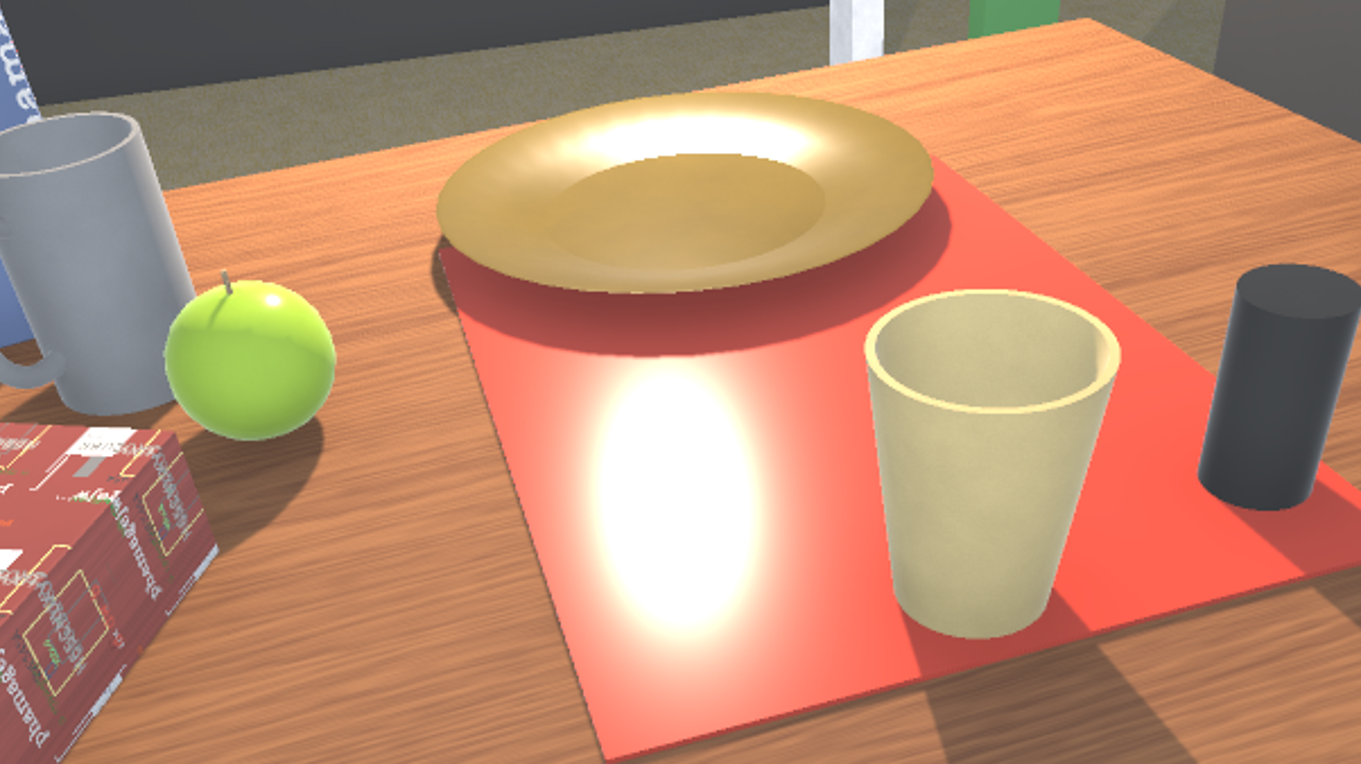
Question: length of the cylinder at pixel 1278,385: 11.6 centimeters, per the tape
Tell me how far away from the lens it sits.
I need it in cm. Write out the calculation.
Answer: Real size = 11.6 cm (as stated)
Edges: (1246, 508), (1307, 265)
Size in pixels = √((1307 - 1246)² + (508 - 265)²) = 251 px
Focal length ≈ 1280 px
Depth = focal length × real size / size in pixels = 1280 × 11.6 / 251 = 59.2 cm
